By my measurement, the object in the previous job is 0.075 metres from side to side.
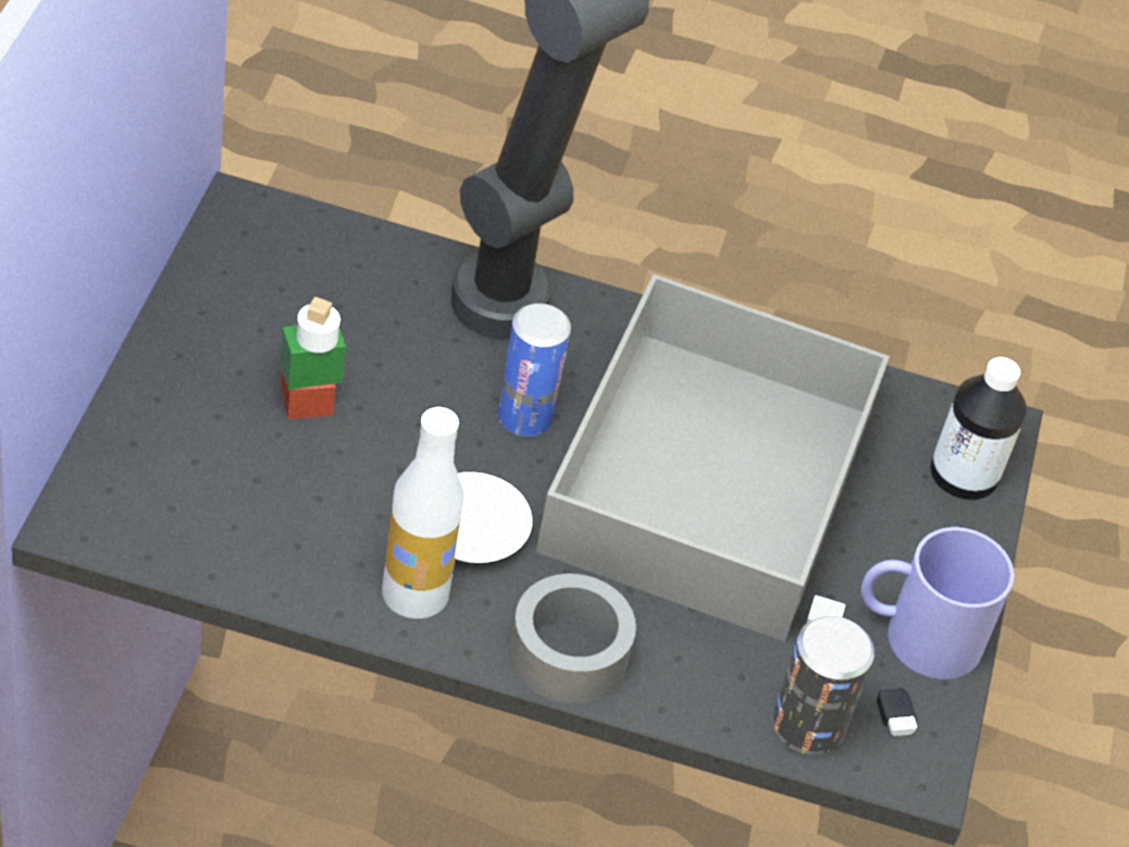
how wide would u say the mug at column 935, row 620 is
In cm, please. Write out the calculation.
Depth ≈ 231.4 cm
Endpoints: (888, 638), (1011, 565)
Apparent size = √((1011 - 888)² + (638 - 565)²) = 143 px
Focal length ≈ 2580 px
Actual size = depth × apparent size / focal length = 231.4 × 143 / 2580 = 12.8 cm
